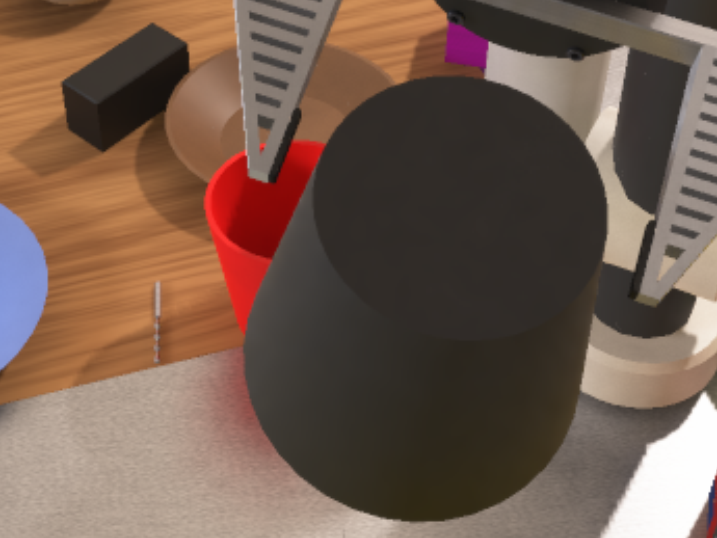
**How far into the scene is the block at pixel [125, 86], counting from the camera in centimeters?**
around 85.6 centimeters

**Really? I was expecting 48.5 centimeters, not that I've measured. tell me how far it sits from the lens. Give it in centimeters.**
around 85.6 centimeters

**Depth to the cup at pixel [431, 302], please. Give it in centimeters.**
around 29.4 centimeters

